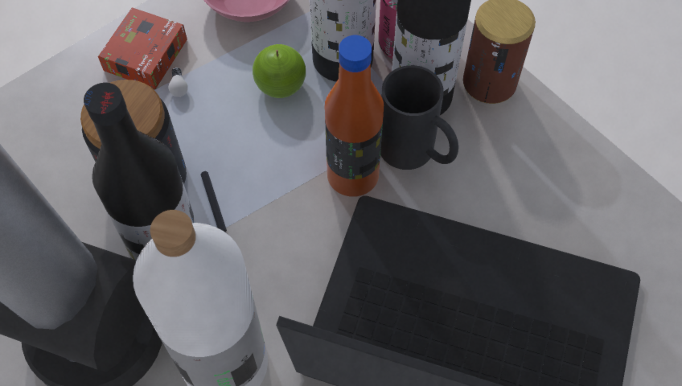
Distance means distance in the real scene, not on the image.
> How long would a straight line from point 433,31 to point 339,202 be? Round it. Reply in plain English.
The Euclidean distance from point 433,31 to point 339,202 measures 22 cm.
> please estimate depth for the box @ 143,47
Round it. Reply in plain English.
The box @ 143,47 sits 103 cm from the camera.
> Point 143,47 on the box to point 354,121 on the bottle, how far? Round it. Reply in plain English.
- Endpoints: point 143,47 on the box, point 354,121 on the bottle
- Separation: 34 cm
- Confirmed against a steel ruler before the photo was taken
Measured point to point, point 143,47 on the box and point 354,121 on the bottle are 34 cm apart.
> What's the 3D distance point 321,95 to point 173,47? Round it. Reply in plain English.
A straight line from point 321,95 to point 173,47 would be 19 cm long.
